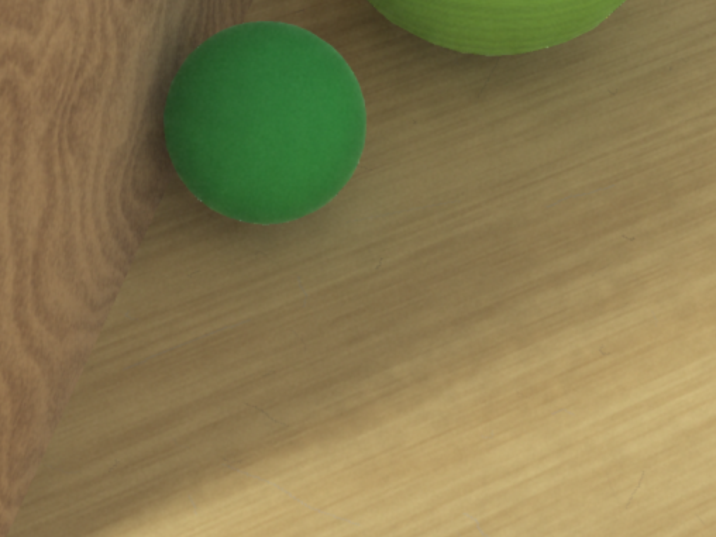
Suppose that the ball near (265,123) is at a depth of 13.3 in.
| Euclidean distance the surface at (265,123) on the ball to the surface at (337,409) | 2.4 in |
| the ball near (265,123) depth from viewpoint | 13.3 in |
